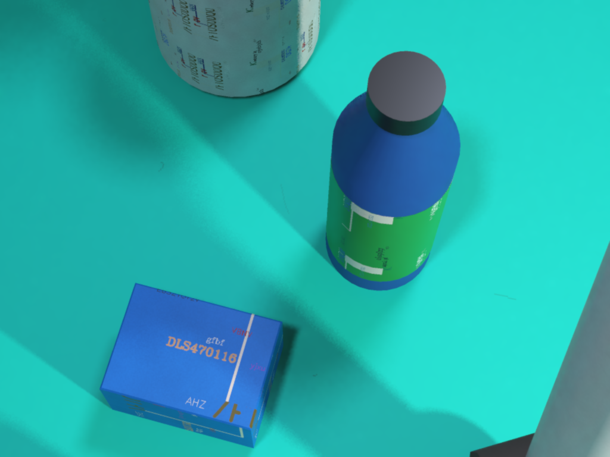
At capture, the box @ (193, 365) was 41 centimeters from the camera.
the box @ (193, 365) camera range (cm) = 41
